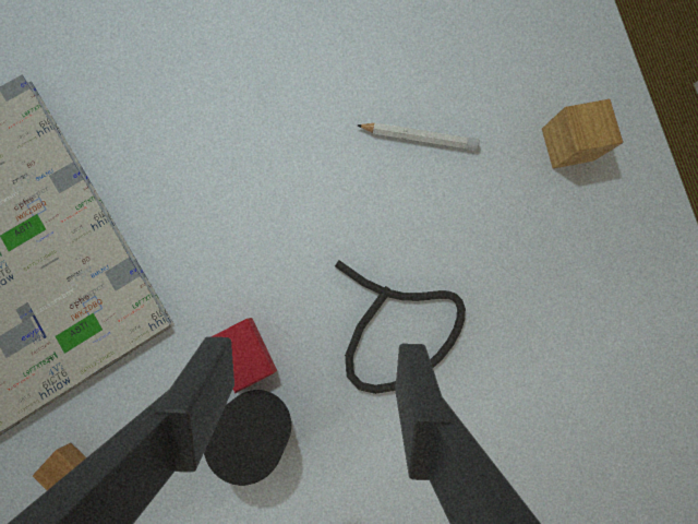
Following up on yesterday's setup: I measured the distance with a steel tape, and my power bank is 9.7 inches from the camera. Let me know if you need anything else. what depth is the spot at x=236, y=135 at approx. 12.5 inches
